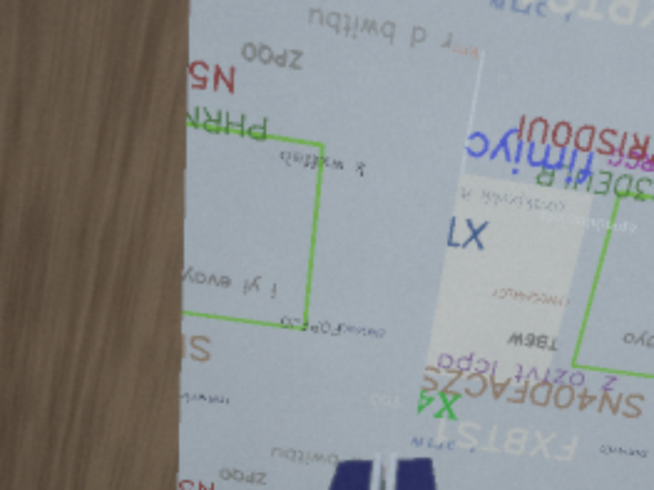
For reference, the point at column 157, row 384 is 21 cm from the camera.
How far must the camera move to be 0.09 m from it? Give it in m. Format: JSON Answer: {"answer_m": 0.12}
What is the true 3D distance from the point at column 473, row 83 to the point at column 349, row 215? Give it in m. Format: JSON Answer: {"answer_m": 0.04}
